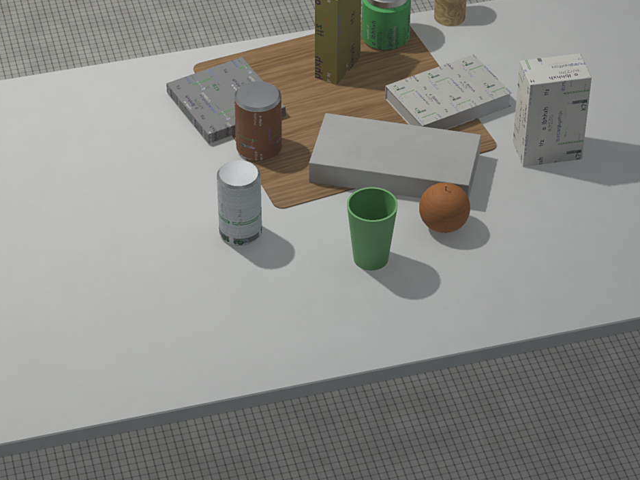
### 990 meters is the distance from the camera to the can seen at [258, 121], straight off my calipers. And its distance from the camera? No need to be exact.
I think there's been a mix-up: it looks like 3.2 meters, not 990 meters.

